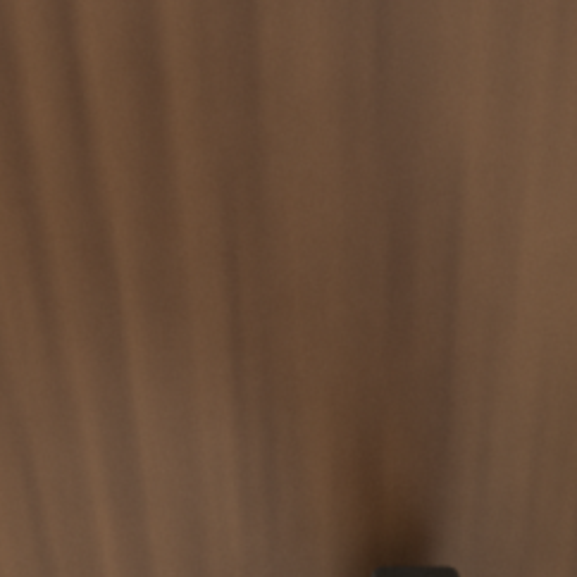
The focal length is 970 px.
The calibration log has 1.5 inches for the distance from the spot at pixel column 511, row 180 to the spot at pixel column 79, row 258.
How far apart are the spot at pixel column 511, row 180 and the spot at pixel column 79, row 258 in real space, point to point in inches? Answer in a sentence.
From the spot at pixel column 511, row 180 to the spot at pixel column 79, row 258 it is 1.5 inches.
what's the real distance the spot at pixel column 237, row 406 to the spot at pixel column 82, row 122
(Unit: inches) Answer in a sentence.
Taking depth into account, the spot at pixel column 237, row 406 and the spot at pixel column 82, row 122 are 1.2 inches apart.
